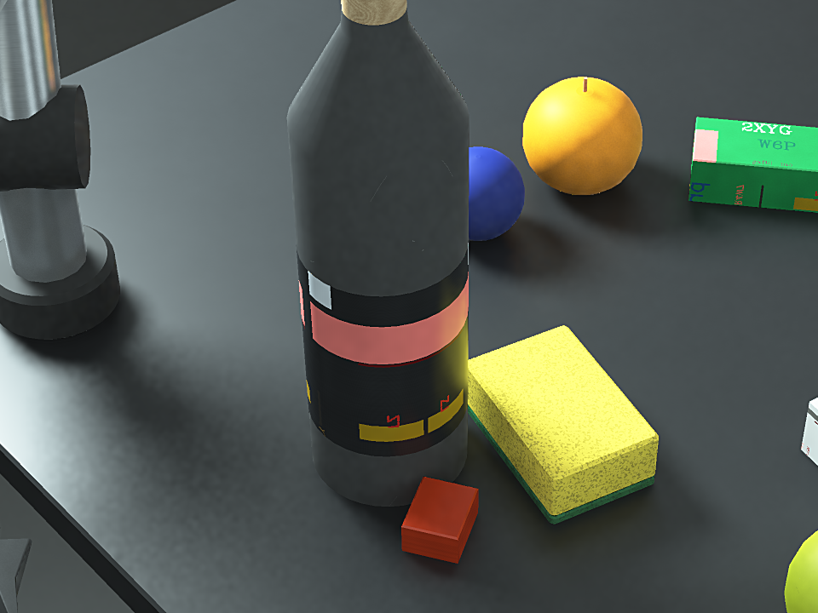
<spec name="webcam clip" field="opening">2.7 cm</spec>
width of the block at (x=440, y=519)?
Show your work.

Depth ≈ 100.9 cm
Endpoints: (408, 512), (471, 527)
Apparent size = sqrt((471 - 408)^2 + (527 - 512)^2) = 65 px
Focal length ≈ 1900 px
True size = depth * apparent size / focal length = 100.9 * 65 / 1900 = 3.5 cm
